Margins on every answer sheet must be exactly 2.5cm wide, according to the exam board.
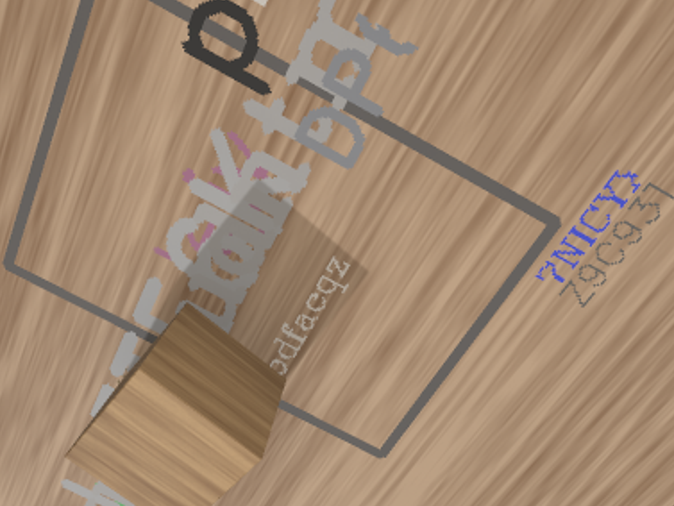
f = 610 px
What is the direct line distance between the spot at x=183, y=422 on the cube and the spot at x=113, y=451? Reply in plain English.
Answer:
Going straight from the spot at x=183, y=422 on the cube to the spot at x=113, y=451 covers 2.6cm.
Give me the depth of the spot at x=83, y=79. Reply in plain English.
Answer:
Along the camera's viewing axis, the spot at x=83, y=79 is 18.7cm out.
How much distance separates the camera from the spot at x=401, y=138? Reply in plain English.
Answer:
Seen from the camera, the spot at x=401, y=138 lies at a depth of 18.5cm.
